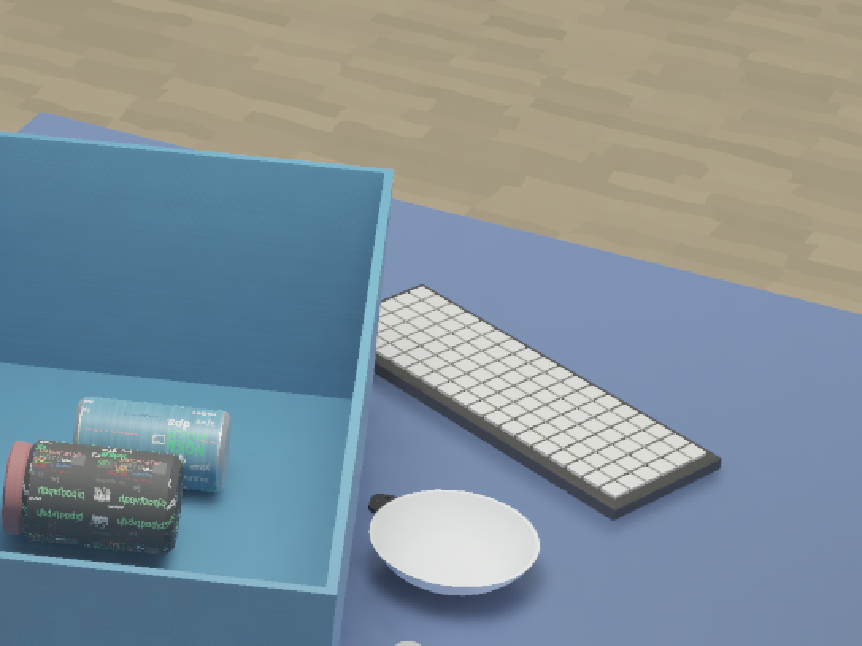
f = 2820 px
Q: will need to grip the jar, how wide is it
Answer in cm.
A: 8 centimeters.
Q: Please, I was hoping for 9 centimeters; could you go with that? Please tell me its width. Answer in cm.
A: 8 centimeters.
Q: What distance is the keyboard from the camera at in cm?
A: 239 centimeters.
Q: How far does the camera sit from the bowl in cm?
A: 224 centimeters.
